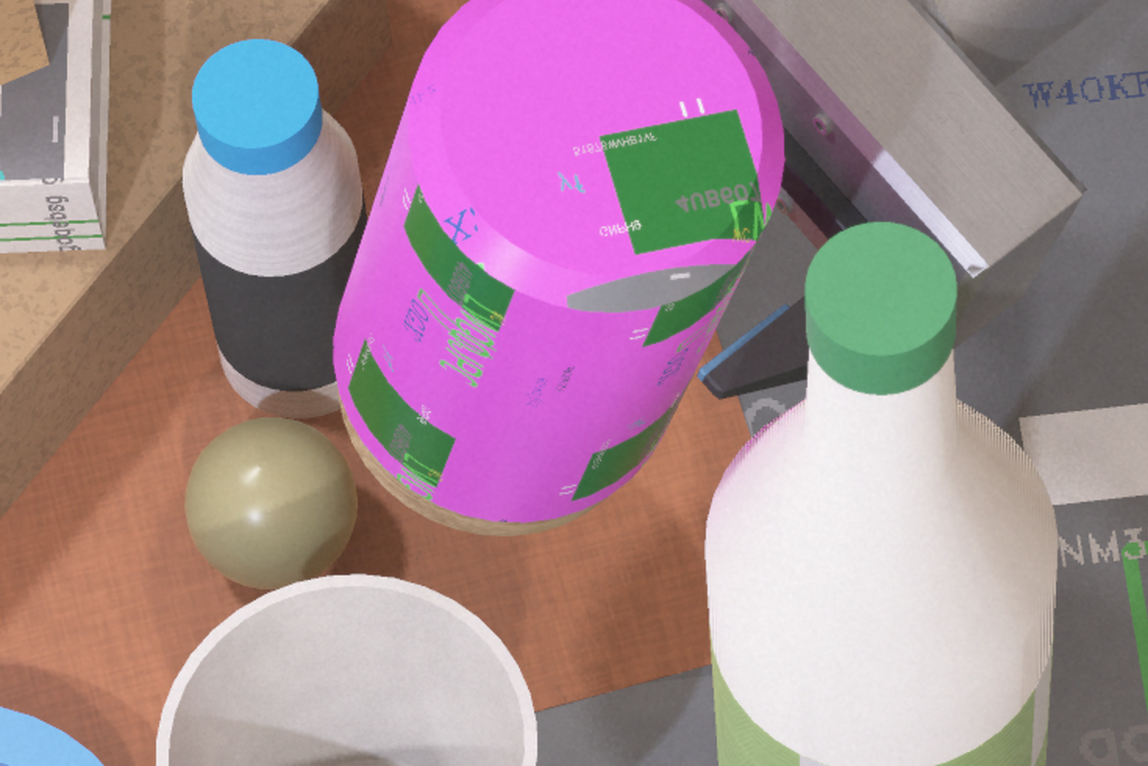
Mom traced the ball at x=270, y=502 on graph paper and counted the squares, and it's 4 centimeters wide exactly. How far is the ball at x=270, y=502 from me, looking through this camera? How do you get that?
Physical span = 4.0 cm (your figure)
Endpoints: (185, 503), (356, 503)
Span in the image = 356 - 185 = 171 px
Focal length ≈ 5700 px
Distance = focal length × physical span / span in the image = 5700 × 4.0 / 171 = 133.3 cm
